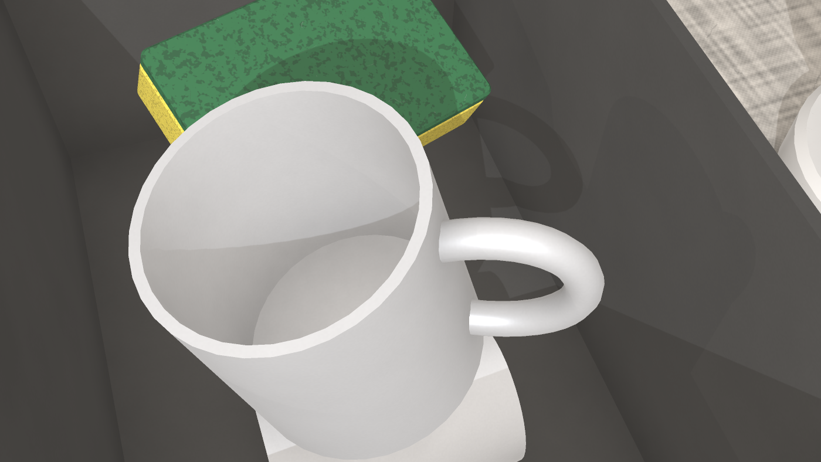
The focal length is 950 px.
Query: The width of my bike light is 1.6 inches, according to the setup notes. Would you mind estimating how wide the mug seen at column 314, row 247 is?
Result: 2.8 inches.
